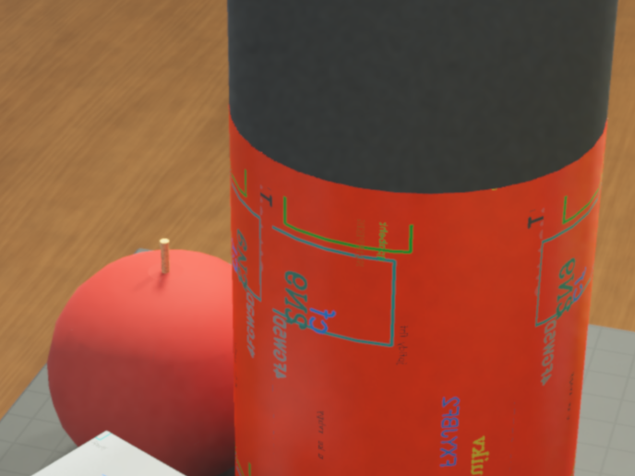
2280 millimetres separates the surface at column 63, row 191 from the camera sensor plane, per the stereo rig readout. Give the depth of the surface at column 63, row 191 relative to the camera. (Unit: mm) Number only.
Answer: 2280
